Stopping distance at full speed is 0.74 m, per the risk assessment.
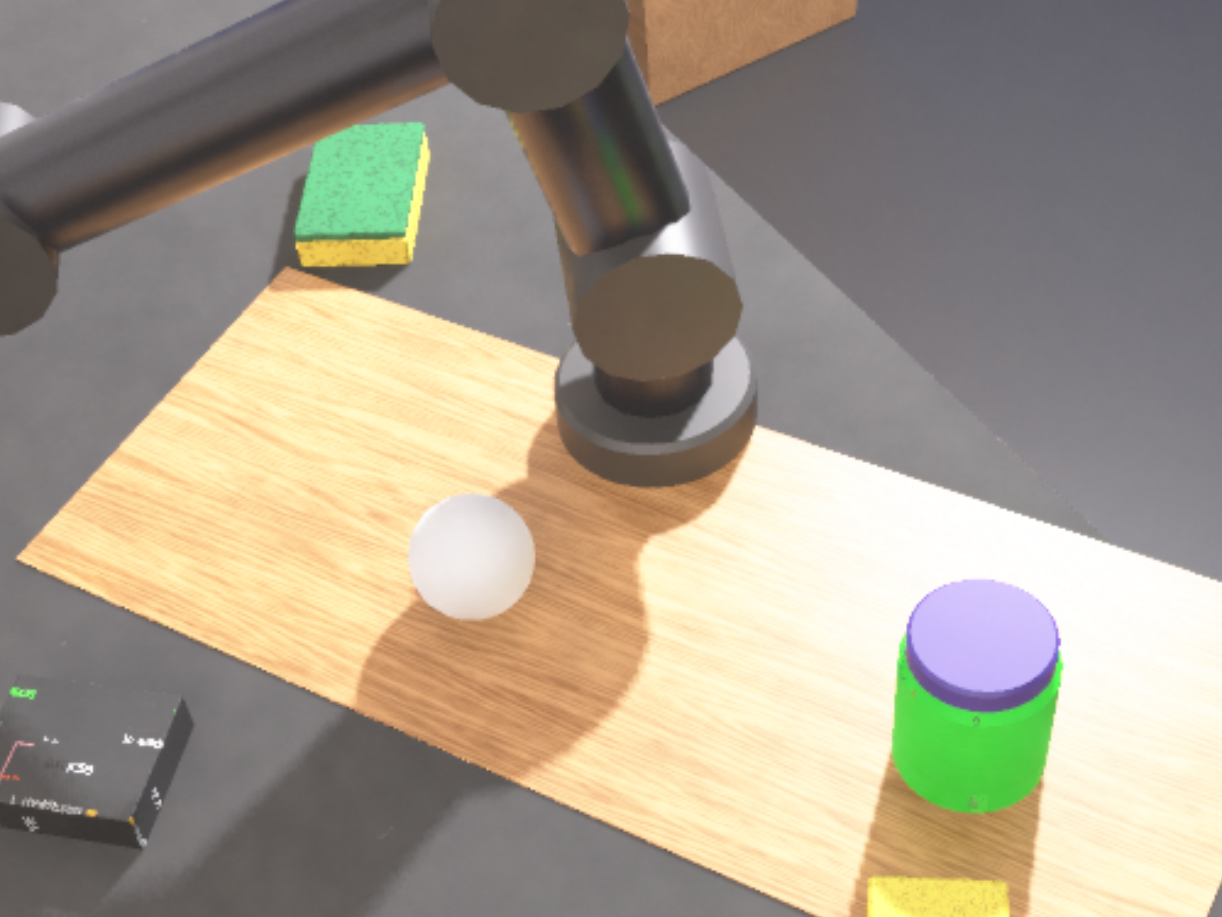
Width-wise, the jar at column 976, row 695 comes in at 0.071 m.
